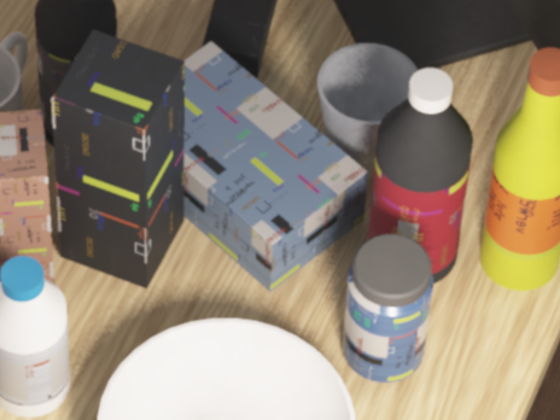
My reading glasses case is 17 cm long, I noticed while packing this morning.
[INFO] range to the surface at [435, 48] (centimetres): 224
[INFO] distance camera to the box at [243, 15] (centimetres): 223
